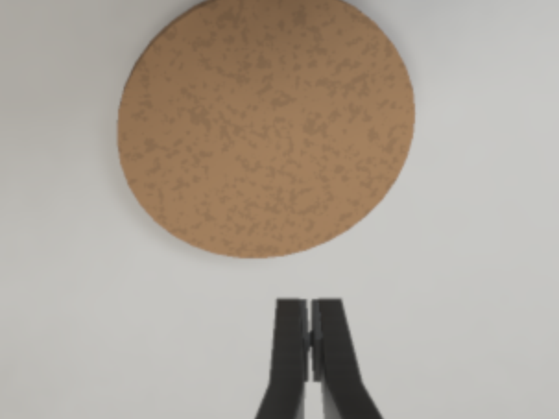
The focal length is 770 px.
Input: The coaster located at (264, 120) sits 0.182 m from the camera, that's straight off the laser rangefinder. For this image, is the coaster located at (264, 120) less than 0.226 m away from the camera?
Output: Yes
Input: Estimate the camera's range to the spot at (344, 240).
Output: 0.209 m
